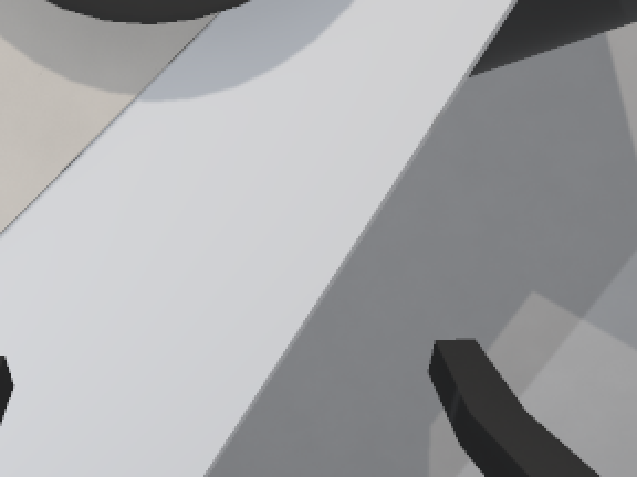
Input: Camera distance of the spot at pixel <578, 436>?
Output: About 49.7 in
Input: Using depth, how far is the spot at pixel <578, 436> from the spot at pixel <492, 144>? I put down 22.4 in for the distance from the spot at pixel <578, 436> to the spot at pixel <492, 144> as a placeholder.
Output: About 22.6 in
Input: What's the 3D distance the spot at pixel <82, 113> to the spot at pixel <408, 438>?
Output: About 45 in
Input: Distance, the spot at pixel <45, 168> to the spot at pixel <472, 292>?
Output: About 41.2 in
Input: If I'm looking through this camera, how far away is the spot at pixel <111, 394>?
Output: About 10.5 in
